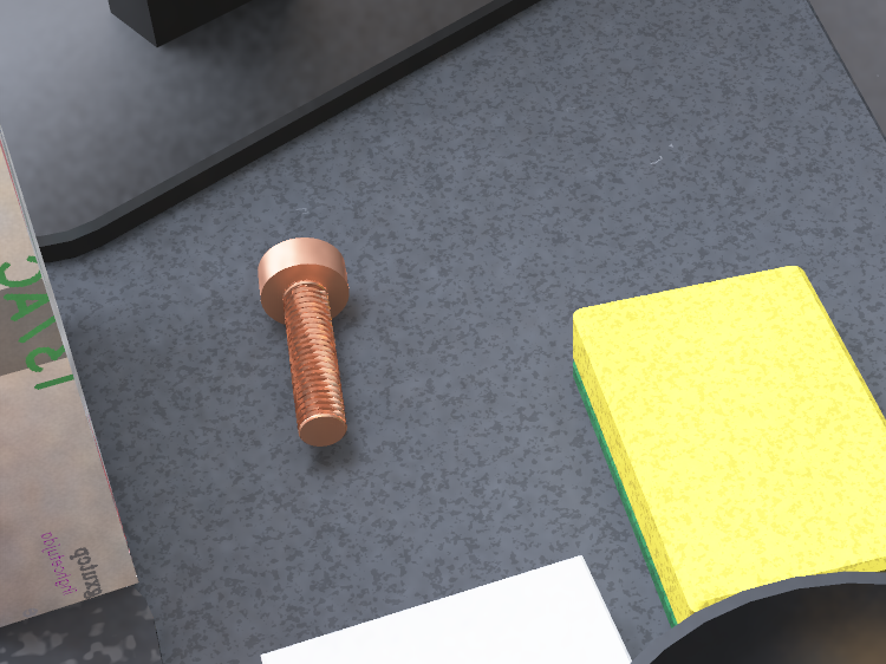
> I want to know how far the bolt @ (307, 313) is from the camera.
16.6 in.
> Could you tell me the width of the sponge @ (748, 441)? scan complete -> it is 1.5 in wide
1.5 in.
